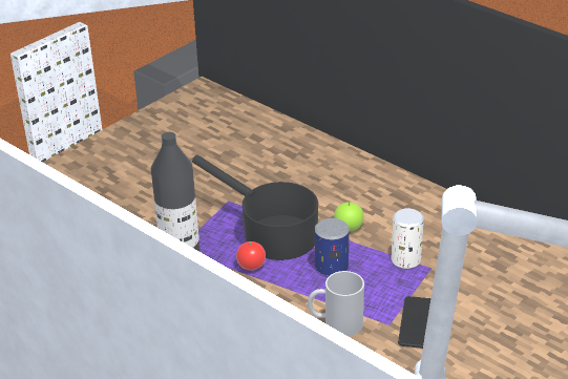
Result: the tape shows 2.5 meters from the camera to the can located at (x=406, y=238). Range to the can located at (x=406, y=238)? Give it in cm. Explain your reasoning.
Distance from the camera = 250.0 cm, as given
So the depth is 250.0 cm.
